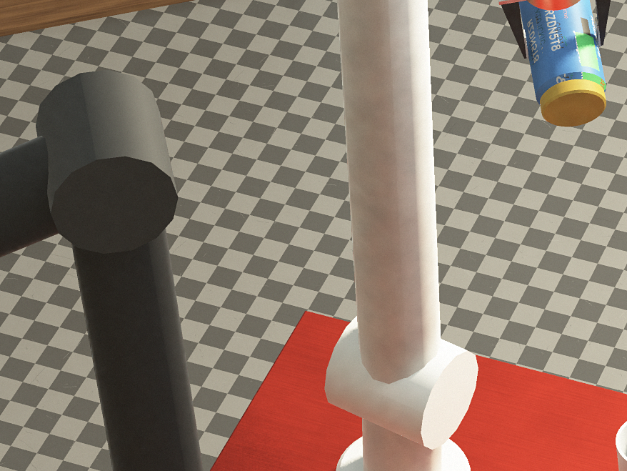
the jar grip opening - 0.06 meters
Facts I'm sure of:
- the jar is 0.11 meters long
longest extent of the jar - 0.11 meters
